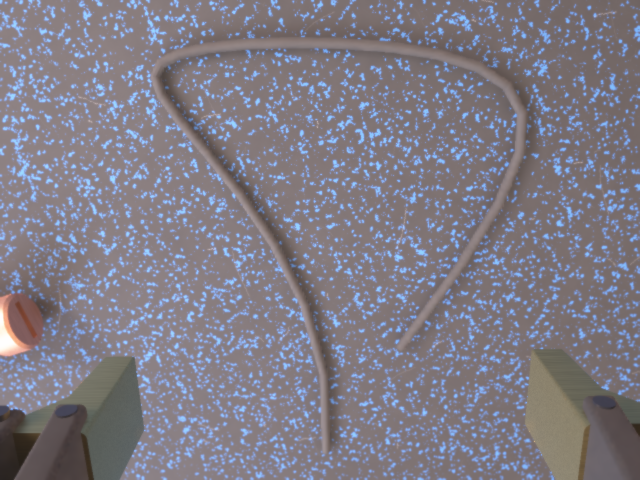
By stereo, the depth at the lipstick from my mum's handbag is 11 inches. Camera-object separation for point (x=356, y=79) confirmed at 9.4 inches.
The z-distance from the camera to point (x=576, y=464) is 4.3 inches.
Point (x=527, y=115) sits 9.4 inches from the camera.
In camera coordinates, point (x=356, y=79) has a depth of 9.4 inches.
